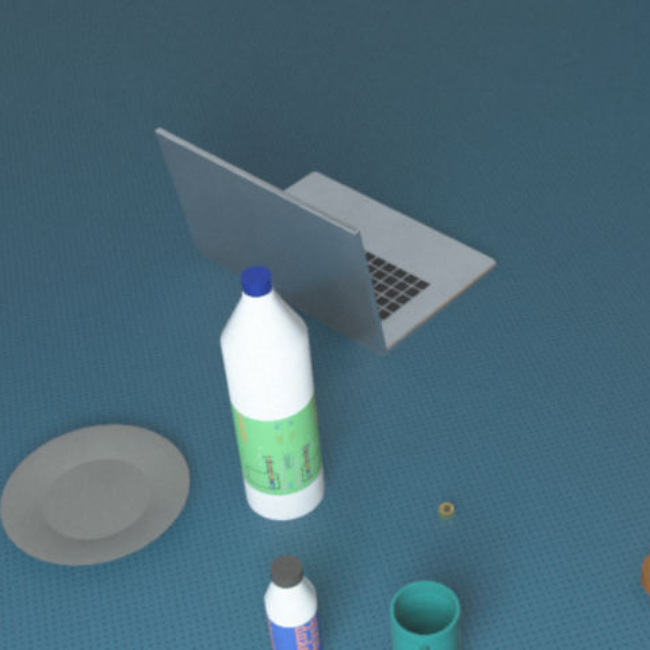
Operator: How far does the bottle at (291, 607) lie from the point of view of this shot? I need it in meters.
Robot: 1.28
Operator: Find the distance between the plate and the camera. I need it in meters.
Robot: 1.53
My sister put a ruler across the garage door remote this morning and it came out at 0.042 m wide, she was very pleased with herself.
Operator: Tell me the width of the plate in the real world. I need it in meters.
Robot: 0.21
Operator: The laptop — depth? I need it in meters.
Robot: 1.61
